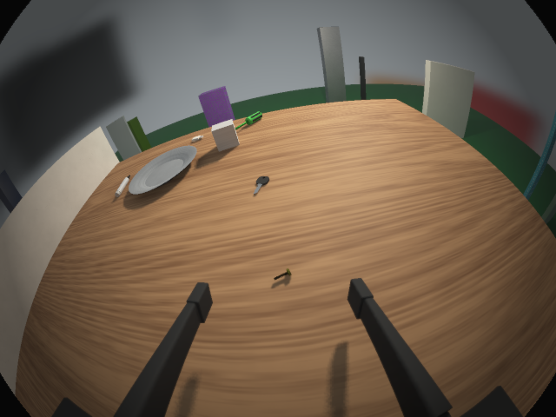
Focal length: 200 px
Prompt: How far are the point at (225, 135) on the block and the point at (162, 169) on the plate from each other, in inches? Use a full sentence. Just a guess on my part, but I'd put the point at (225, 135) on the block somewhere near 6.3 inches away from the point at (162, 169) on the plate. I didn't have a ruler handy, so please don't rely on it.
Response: The straight-line distance between the point at (225, 135) on the block and the point at (162, 169) on the plate is 6.7 inches.

